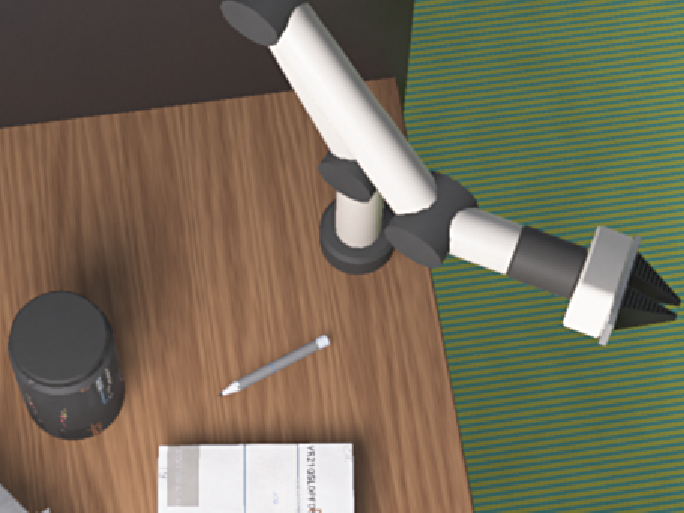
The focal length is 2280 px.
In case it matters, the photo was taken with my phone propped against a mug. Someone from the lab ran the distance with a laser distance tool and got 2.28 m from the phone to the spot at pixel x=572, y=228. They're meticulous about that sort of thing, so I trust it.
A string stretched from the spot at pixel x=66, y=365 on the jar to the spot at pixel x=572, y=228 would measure 0.85 m.
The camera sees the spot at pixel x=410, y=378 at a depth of 1.68 m.
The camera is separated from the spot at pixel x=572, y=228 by 2.28 m.
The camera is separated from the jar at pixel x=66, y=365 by 1.55 m.
